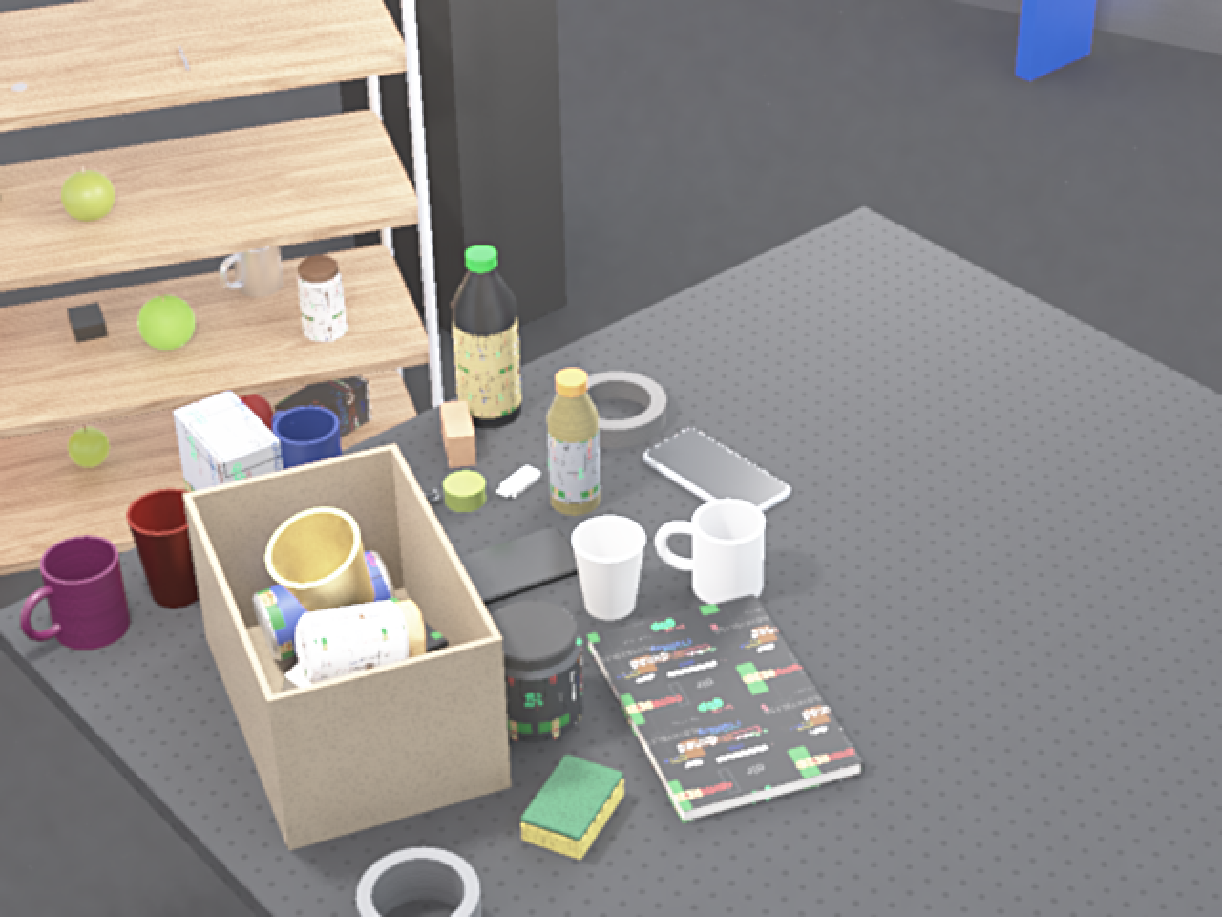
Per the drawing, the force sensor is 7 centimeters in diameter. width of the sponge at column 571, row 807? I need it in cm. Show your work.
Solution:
Depth ≈ 195.8 cm
Endpoints: (544, 787), (603, 826)
Size in the image = √((603 - 544)² + (826 - 787)²) = 71 px
Focal length ≈ 2300 px
Actual size = depth × size in the image / focal length = 195.8 × 71 / 2300 = 6.0 cm
